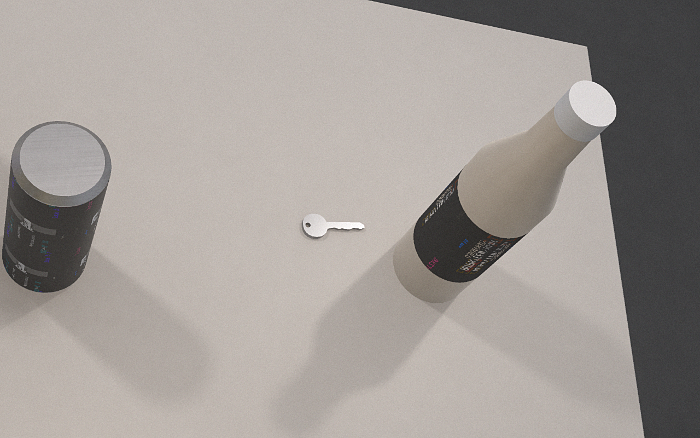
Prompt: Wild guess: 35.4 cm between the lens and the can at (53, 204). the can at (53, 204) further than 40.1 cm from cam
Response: yes

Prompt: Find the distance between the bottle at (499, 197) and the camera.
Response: 62.5 cm

